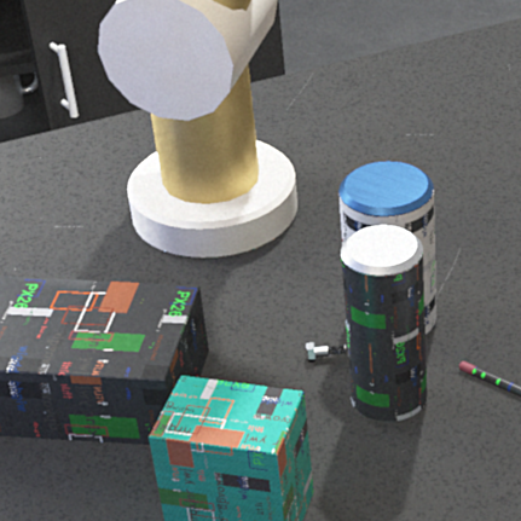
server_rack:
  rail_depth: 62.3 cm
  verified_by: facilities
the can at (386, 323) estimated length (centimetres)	13.9
